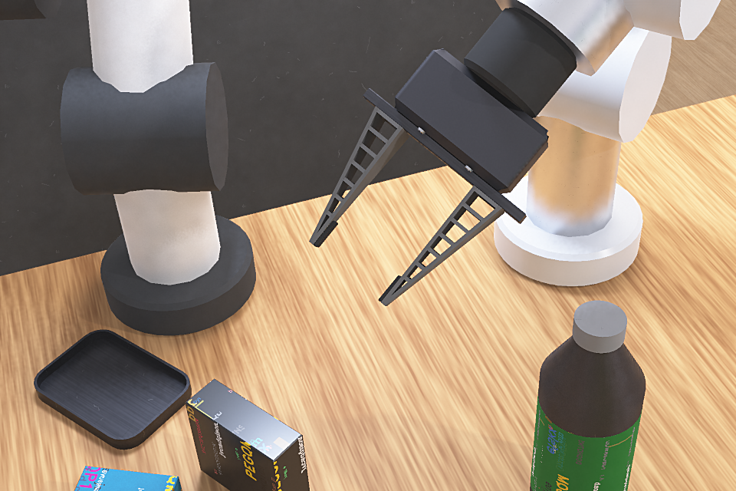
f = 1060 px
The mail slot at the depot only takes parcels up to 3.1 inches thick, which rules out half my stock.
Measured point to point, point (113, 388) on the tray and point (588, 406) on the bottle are 14.7 inches apart.
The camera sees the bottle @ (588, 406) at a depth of 24.2 inches.
